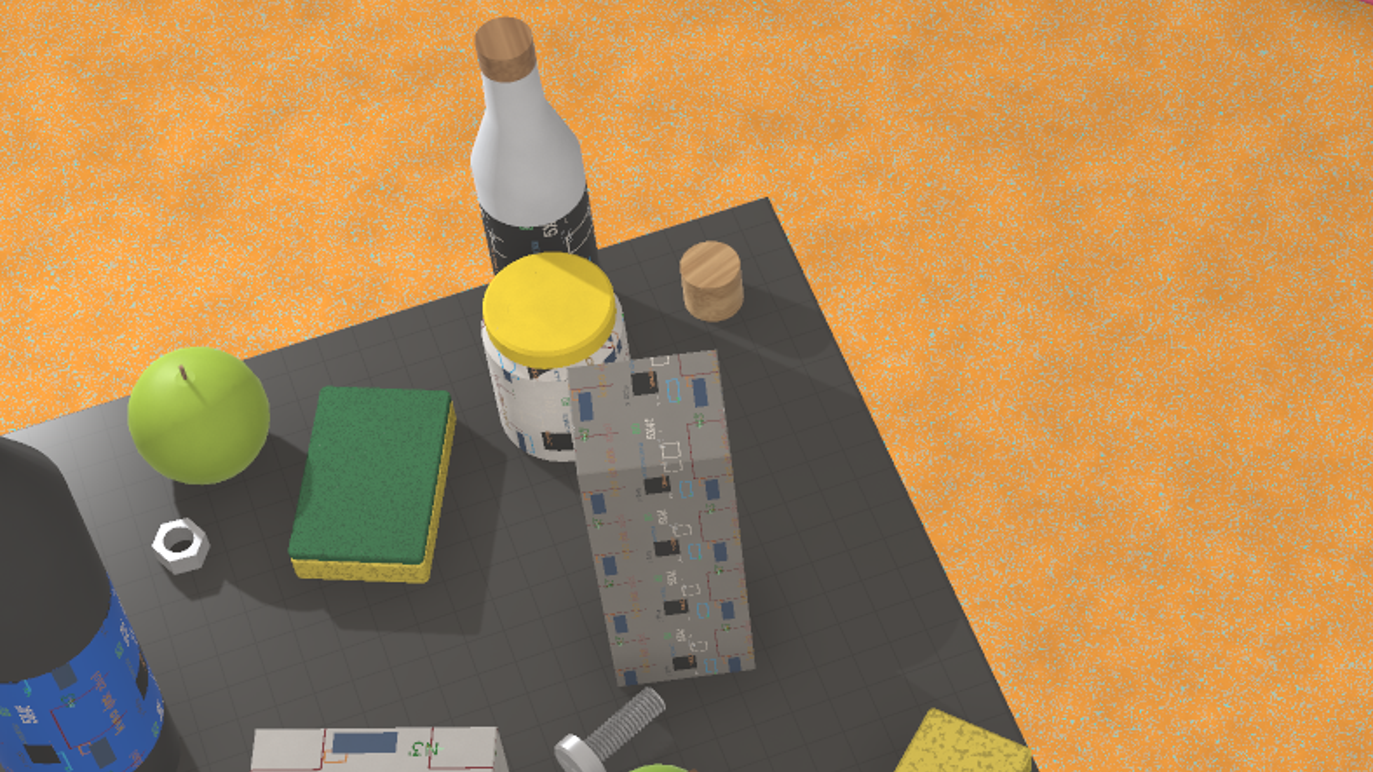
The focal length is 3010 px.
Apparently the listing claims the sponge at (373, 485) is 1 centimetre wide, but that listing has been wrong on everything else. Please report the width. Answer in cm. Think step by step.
Distance from the camera ≈ 165.1 cm
Opposite edges: (303, 472), (442, 496)
Size in pixels = √((442 − 303)² + (496 − 472)²) = 141 px
Physical size = distance from the camera × size in pixels / focal length = 165.1 × 141 / 3010 = 7.7 cm
